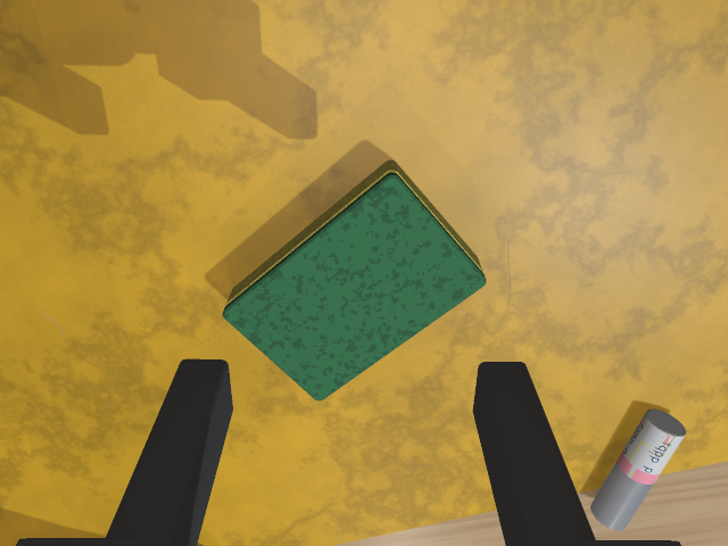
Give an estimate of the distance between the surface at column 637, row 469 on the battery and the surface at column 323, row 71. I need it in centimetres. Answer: 25.6cm.
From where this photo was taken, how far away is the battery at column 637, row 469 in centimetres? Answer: 32.6cm.
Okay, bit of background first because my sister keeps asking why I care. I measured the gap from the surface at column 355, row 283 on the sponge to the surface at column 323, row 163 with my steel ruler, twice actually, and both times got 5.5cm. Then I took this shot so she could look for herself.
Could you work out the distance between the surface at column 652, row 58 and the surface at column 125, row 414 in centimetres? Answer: 30.8cm.
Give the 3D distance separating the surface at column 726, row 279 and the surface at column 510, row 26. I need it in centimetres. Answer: 16.2cm.
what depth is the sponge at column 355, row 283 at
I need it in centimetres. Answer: 27.2cm.
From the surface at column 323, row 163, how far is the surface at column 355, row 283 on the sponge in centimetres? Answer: 5.5cm.
